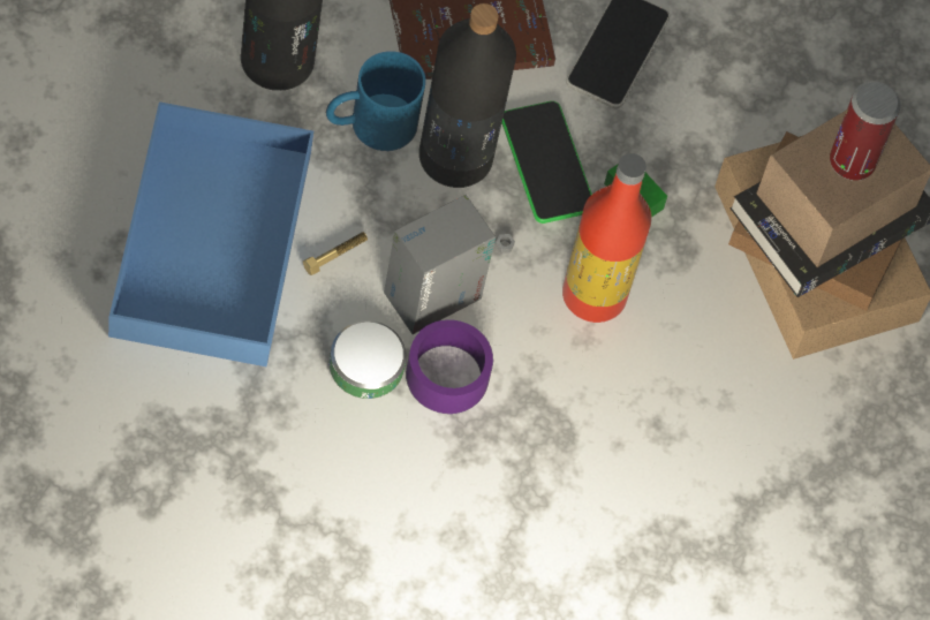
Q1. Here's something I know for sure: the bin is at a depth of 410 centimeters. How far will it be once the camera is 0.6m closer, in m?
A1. 3.5m

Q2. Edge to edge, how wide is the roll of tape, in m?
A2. Roughly 0.09m

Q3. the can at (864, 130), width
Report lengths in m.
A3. Roughly 0.05m

